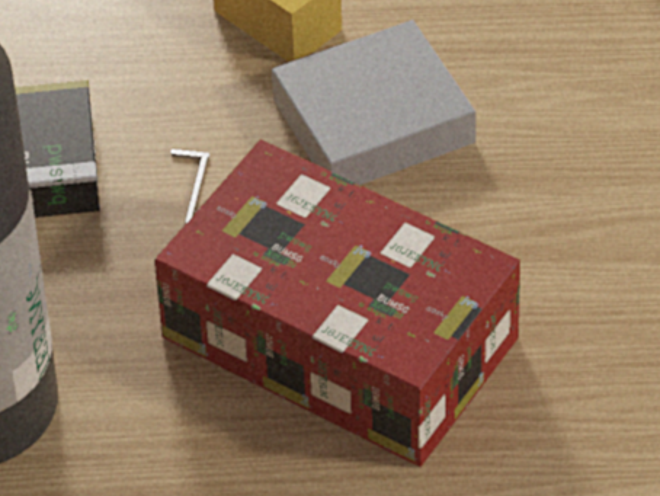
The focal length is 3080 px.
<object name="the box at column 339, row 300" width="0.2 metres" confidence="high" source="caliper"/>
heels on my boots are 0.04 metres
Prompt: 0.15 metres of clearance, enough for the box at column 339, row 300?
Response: No

